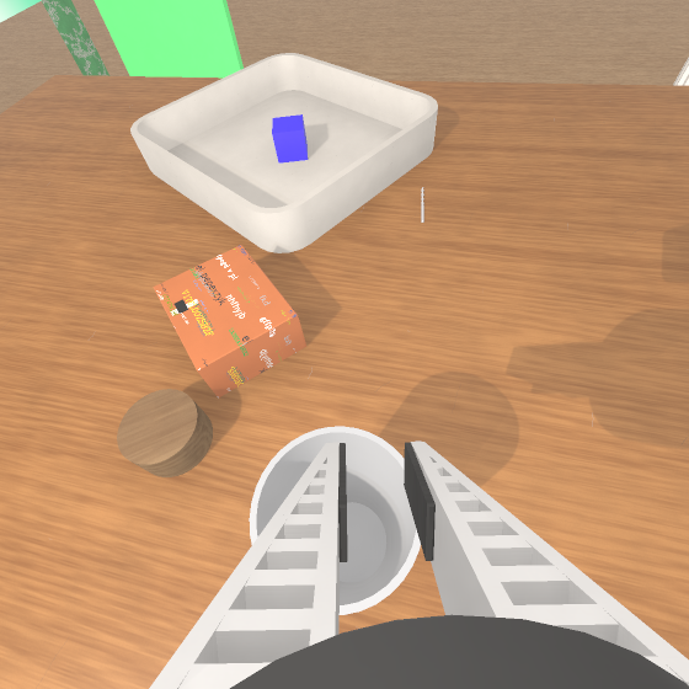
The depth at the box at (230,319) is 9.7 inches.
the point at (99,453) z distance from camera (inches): 9.5
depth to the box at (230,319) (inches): 9.7
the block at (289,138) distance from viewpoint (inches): 15.2
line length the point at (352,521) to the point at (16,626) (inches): 6.9
